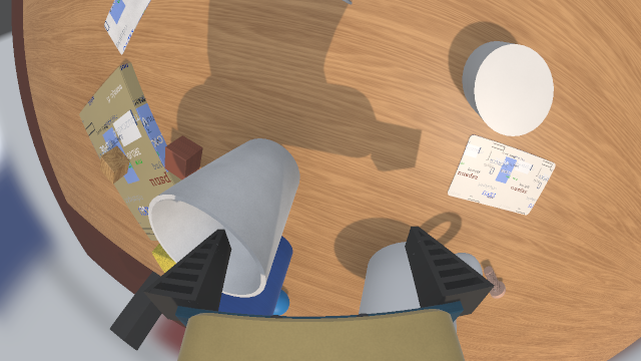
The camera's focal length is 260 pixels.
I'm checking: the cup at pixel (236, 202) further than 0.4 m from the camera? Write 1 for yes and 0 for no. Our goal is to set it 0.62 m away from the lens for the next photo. 0
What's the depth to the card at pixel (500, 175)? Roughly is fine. 0.17 m
